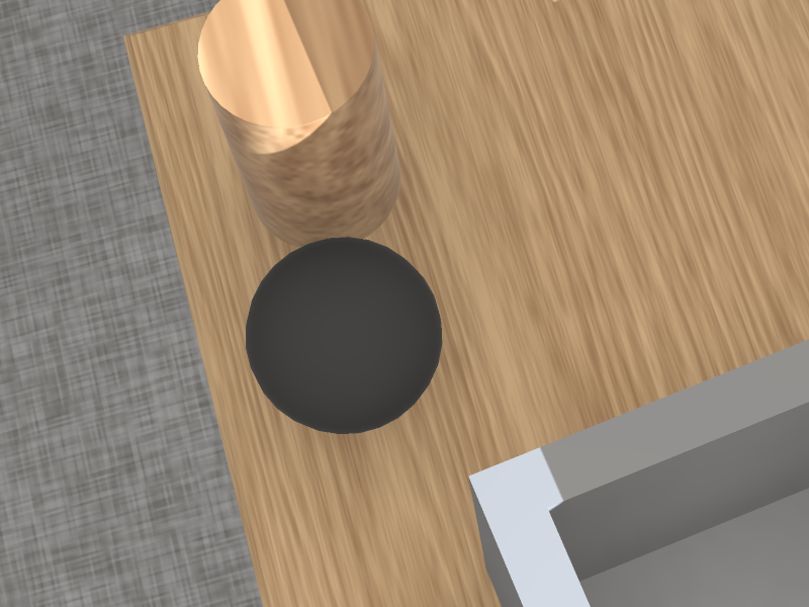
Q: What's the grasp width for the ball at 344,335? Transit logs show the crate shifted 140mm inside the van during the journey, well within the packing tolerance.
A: 42mm
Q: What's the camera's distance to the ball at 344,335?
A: 386mm
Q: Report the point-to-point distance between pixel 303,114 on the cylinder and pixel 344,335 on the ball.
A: 46mm
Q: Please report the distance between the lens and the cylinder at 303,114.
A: 378mm
